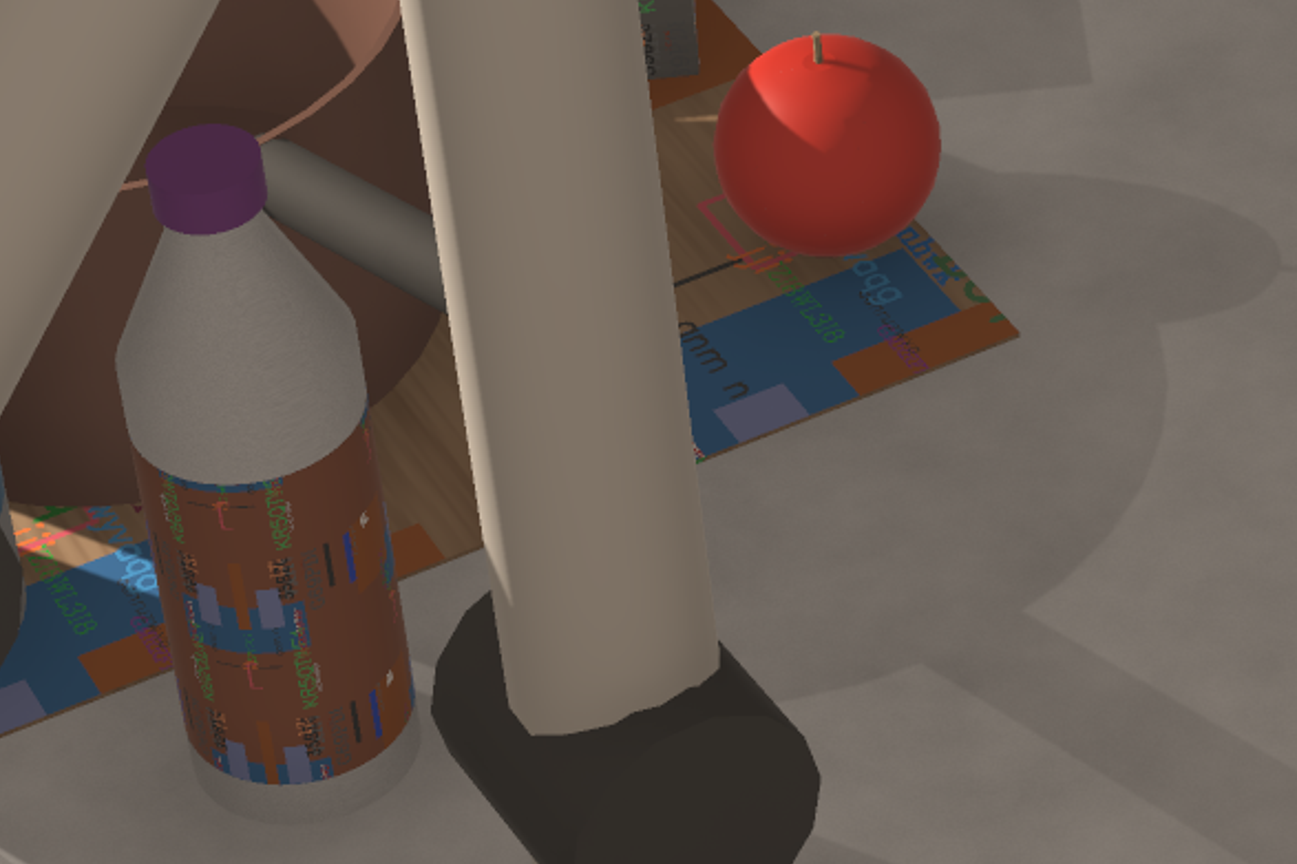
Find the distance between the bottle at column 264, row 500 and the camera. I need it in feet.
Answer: 4.9 ft
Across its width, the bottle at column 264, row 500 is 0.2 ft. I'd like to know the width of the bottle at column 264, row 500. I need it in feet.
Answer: 0.2 ft
